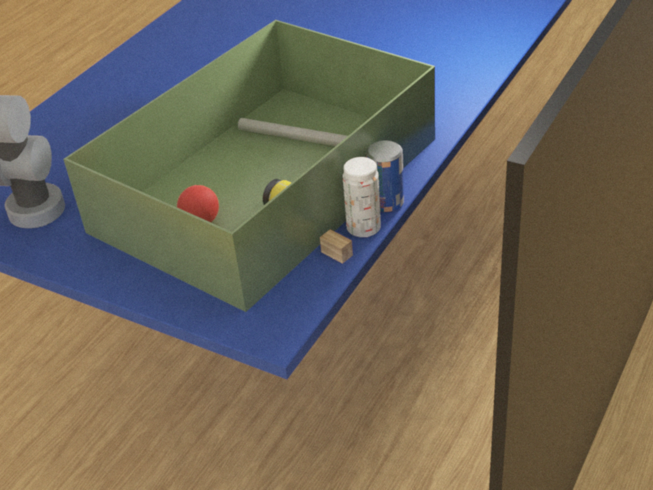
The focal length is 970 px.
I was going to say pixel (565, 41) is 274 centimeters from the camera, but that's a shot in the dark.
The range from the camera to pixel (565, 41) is 367 centimeters.
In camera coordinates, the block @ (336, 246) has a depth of 169 centimeters.
